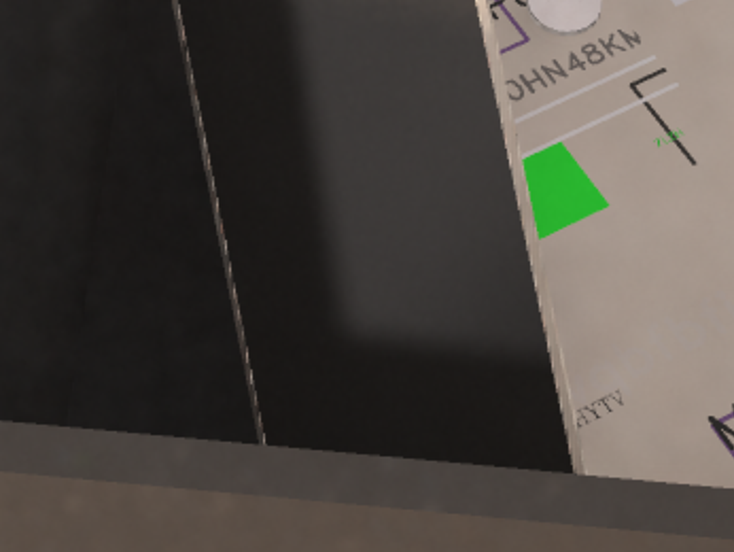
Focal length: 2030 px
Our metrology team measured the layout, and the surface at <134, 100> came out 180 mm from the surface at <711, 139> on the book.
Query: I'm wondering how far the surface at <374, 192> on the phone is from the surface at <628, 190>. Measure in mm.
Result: ~73 mm
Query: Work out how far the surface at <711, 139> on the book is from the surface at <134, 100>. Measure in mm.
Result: 180 mm
